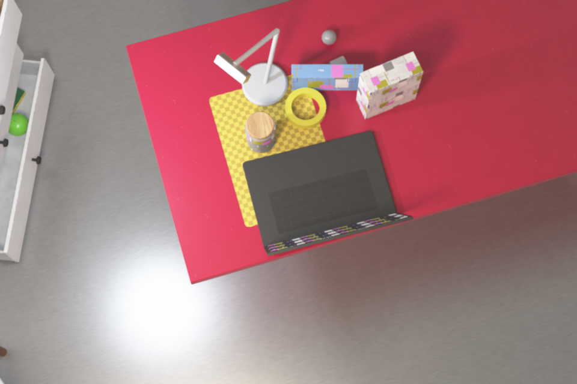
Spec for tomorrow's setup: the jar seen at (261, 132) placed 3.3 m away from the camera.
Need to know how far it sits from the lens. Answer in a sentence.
The camera sees the jar seen at (261, 132) at a depth of 2.6 m.
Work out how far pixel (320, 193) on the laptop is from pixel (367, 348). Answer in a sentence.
The Euclidean distance from pixel (320, 193) on the laptop to pixel (367, 348) measures 0.83 m.
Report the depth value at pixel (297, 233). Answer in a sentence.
The camera is separated from pixel (297, 233) by 2.64 m.
